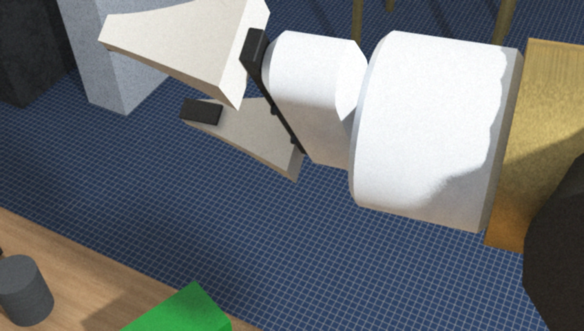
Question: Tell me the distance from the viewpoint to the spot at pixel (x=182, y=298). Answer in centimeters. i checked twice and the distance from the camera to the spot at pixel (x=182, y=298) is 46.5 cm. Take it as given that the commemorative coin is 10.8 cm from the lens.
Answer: 46.5 cm.

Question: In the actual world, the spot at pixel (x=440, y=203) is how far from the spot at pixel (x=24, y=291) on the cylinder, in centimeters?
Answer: 38.7 cm.

